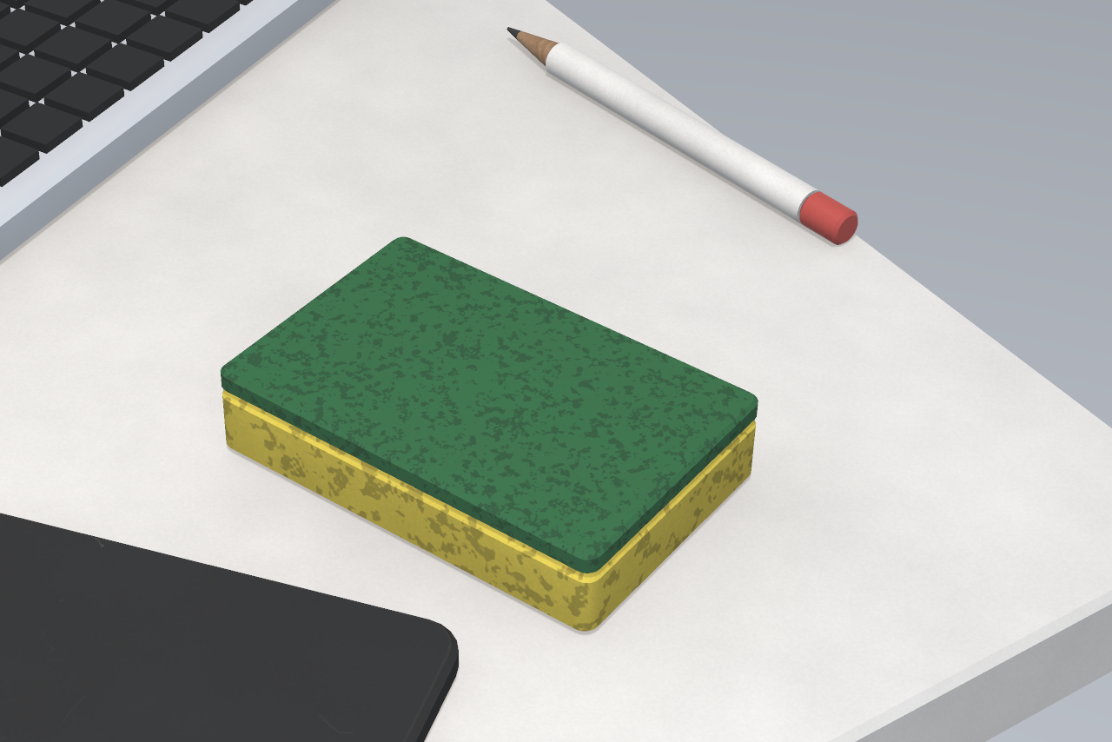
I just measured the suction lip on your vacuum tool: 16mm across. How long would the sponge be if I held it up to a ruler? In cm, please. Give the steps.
Distance ~ 57.2 cm
Edge pixels: (291, 315), (695, 527)
Span in the image = sqrt((695 - 291)**2 + (527 - 315)**2) = 456 px
Focal length ~ 2380 px
Real span = distance * span in the image / focal length = 57.2 * 456 / 2380 = 11.0 cm
